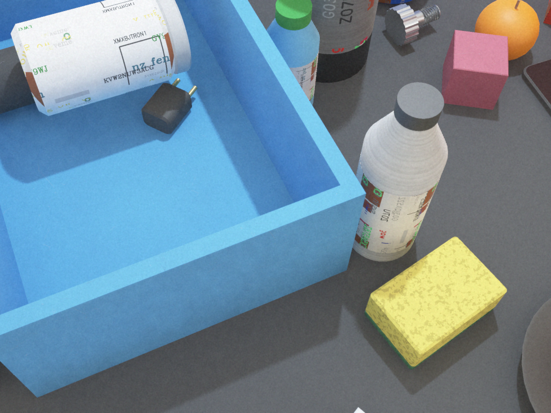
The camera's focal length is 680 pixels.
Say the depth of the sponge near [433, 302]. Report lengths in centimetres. about 51.2 cm
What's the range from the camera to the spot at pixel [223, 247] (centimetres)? about 44 cm
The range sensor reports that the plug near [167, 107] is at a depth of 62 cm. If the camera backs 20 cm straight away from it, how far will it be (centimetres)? 82 cm
